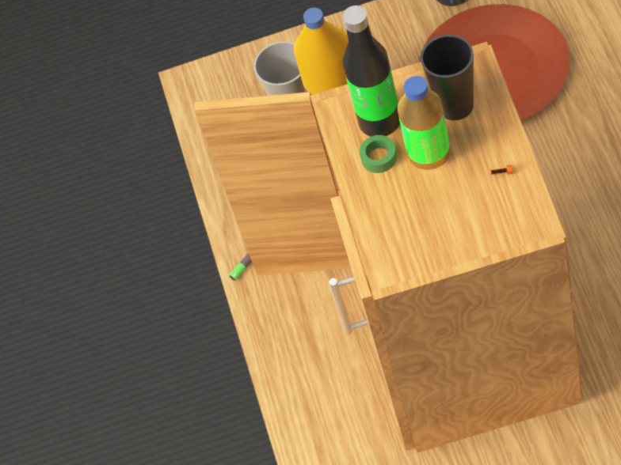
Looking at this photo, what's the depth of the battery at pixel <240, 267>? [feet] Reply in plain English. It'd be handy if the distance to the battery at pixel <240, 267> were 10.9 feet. I'd estimate 9.9 feet.
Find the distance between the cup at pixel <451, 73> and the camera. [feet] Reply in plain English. 8.3 feet.
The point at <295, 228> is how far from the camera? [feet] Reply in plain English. It's roughly 9.5 feet from the lens.
